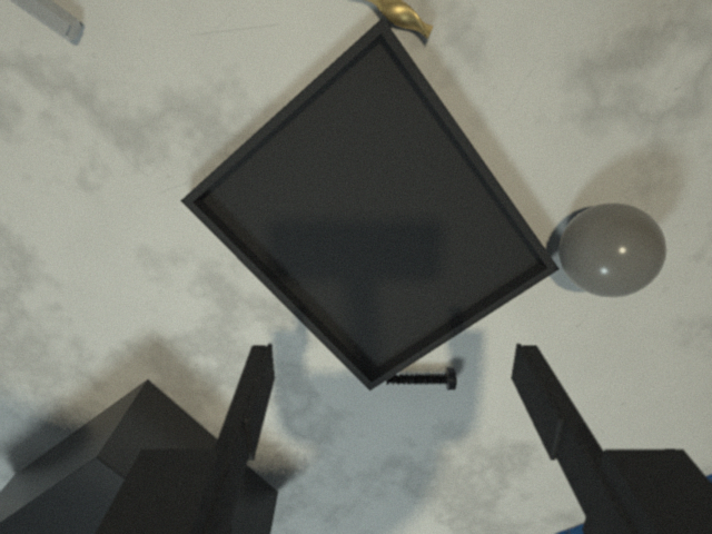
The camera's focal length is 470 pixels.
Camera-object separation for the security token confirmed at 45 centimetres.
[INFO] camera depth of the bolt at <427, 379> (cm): 24
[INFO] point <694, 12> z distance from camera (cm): 18
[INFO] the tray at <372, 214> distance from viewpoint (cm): 21
